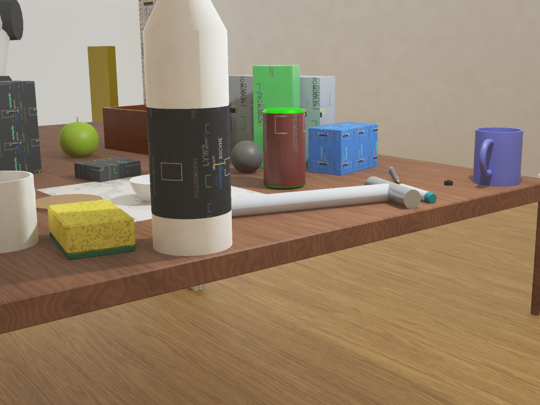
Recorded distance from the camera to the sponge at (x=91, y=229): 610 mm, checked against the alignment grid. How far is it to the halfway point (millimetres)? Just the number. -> 305
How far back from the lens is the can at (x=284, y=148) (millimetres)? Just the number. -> 881
